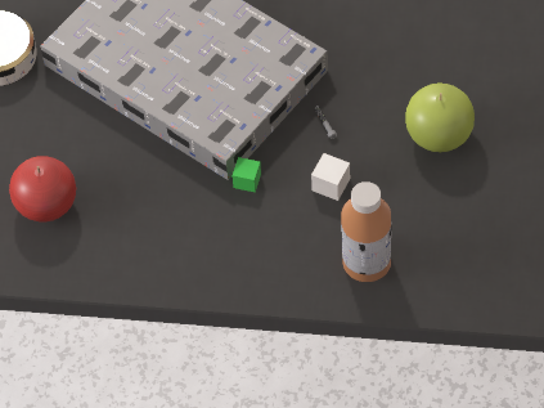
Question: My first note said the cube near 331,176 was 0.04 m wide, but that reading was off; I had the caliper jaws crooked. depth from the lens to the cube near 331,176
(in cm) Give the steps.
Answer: Real size ≈ 3.7 cm
Edge pixels: (314, 170), (347, 183)
Size in the image = √((347 - 314)² + (183 - 170)²) = 35 px
Focal length ≈ 2460 px
Distance = focal length × real size / size in the image = 2460 × 3.7 / 35 = 260.1 cm
